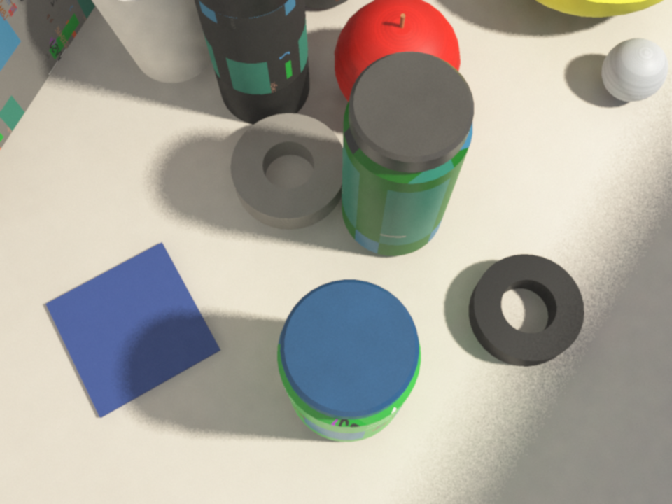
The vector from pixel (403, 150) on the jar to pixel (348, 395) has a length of 11.1cm.
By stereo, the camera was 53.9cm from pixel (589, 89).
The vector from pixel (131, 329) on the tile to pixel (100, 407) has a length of 5.1cm.
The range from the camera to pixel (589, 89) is 53.9cm.
